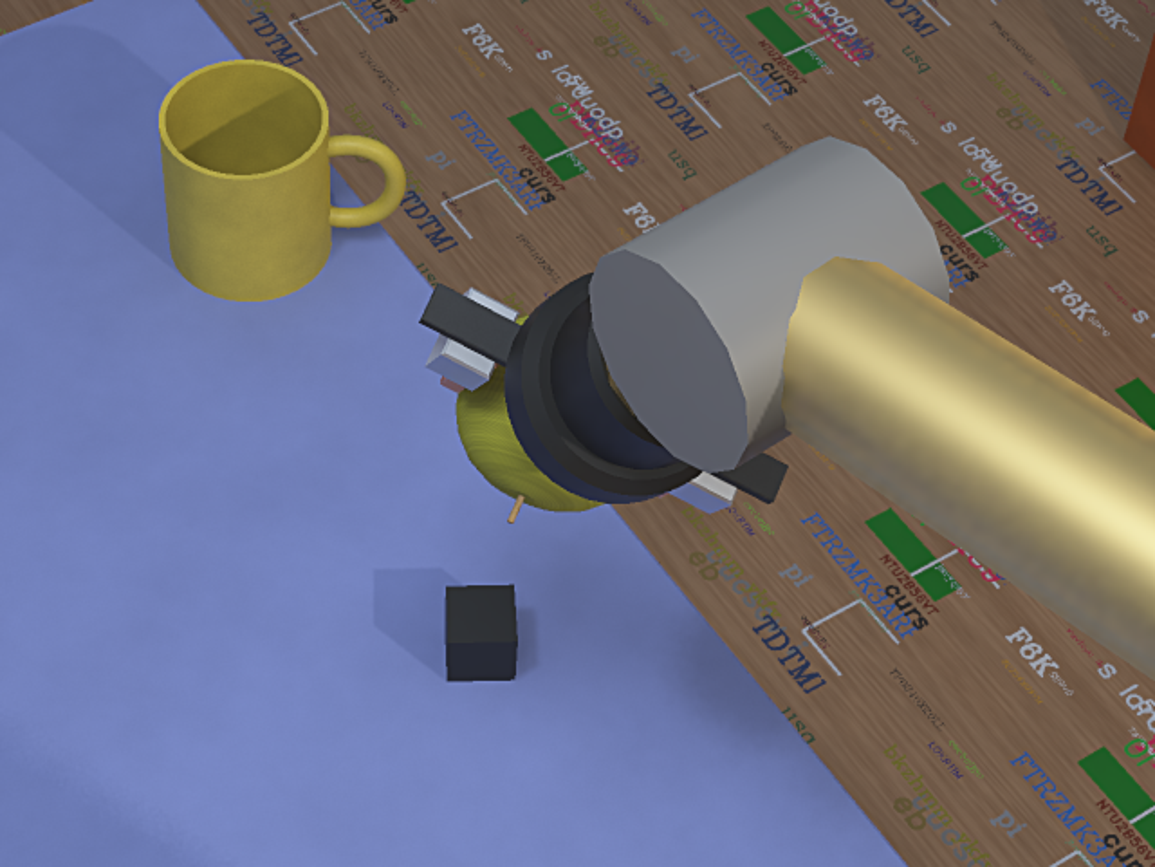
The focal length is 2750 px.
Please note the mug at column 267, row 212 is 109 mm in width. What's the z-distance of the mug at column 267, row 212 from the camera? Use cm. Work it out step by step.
Actual size ≈ 10.9 cm (from the question)
Edge pixels: (170, 244), (328, 111)
Apparent size = √((328 - 170)² + (244 - 111)²) = 207 px
Depth = focal length × actual size / apparent size = 2750 × 10.9 / 207 = 144.8 cm
